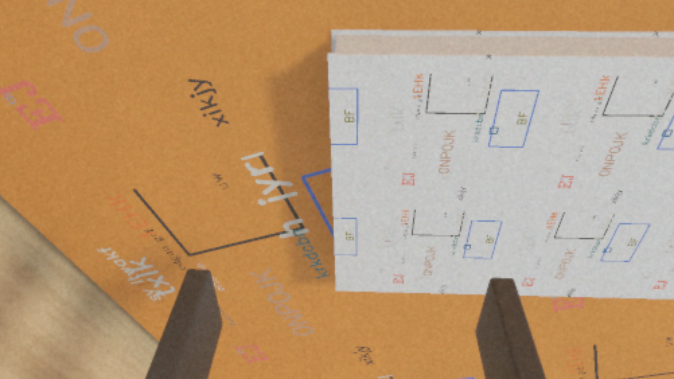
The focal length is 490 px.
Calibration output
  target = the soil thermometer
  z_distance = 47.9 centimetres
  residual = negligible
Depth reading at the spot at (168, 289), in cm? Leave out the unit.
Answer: 27.4
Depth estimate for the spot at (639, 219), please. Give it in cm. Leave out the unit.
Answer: 19.6
